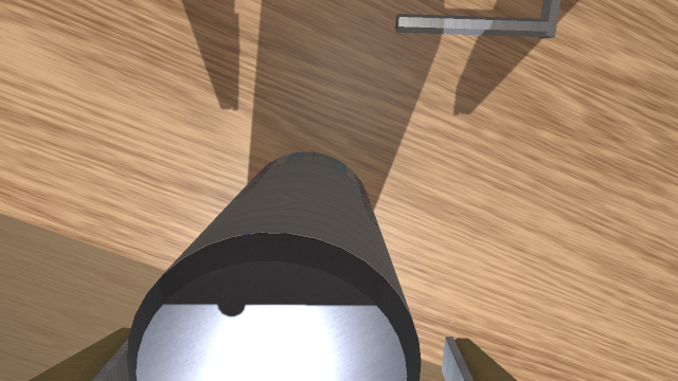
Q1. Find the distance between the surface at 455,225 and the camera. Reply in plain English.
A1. The camera is separated from the surface at 455,225 by 202 mm.

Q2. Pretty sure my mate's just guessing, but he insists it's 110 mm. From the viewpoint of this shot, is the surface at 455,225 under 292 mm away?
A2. yes

